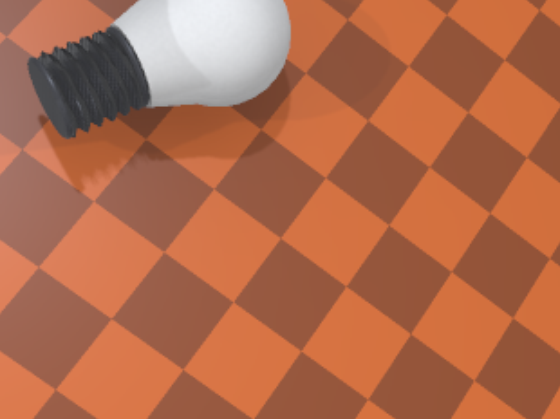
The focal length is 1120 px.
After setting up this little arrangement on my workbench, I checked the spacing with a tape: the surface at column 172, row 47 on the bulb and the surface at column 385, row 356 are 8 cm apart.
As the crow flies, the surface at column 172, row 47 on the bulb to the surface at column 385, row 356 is 8 cm.
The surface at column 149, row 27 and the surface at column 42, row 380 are 7 cm apart.
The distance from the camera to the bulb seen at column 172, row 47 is 23 cm.
